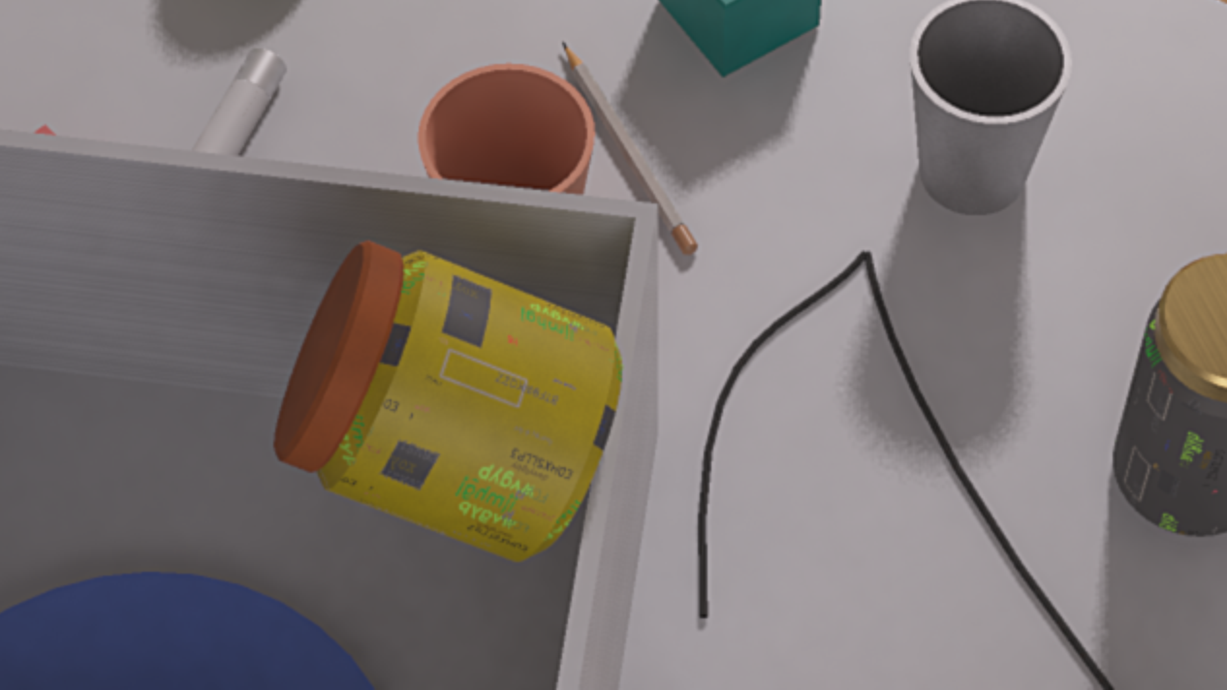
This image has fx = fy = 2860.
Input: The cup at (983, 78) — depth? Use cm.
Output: around 122.9 cm
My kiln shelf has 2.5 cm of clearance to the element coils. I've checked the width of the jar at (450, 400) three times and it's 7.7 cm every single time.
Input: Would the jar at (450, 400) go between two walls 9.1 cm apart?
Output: yes
